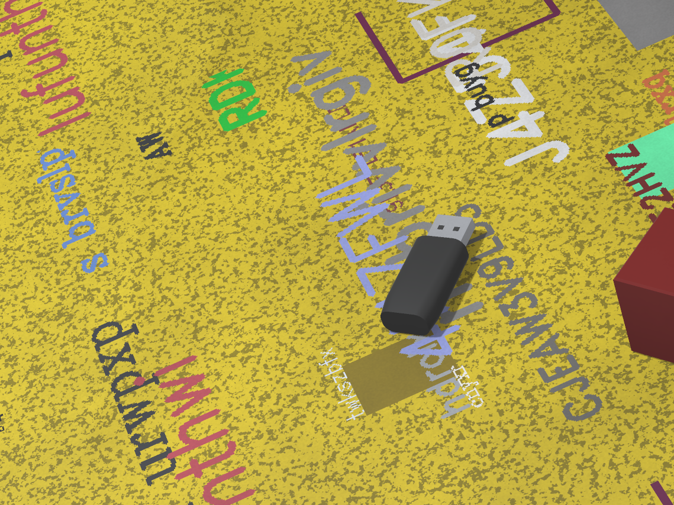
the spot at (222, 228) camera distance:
760 millimetres
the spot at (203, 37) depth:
838 millimetres
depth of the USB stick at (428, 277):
703 millimetres
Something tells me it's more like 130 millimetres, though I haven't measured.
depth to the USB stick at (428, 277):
703 millimetres
